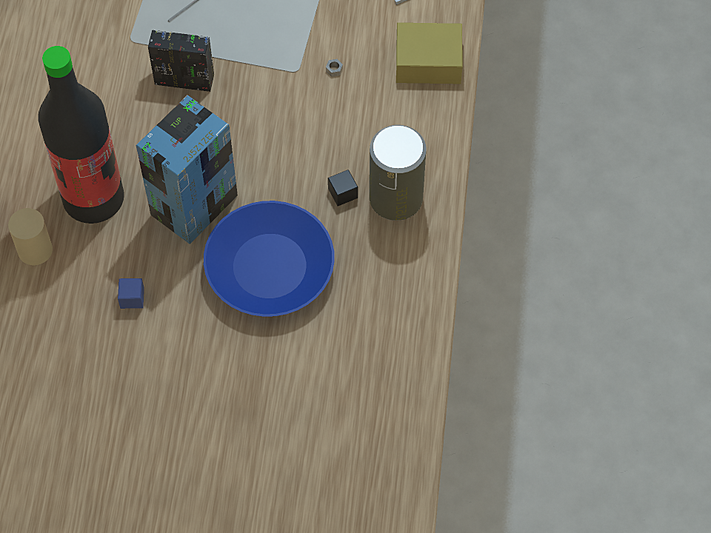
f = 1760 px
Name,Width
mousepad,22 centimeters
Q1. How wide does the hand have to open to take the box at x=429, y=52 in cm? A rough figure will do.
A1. 8 centimeters.

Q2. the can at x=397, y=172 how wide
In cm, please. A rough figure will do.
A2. 6 centimeters.

